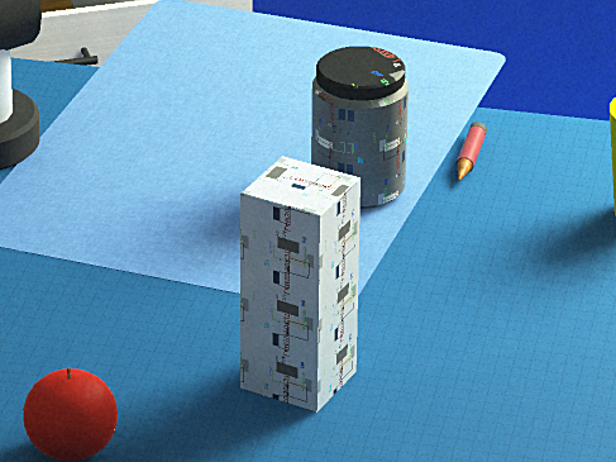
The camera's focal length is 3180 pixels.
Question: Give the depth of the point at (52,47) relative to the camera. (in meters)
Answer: Approximately 4 meters

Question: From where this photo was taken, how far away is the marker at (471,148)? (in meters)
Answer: Approximately 3 meters

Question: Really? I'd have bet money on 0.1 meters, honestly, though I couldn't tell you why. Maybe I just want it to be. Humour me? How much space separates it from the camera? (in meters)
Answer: Approximately 3 meters

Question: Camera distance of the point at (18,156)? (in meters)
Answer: Approximately 2.9 meters

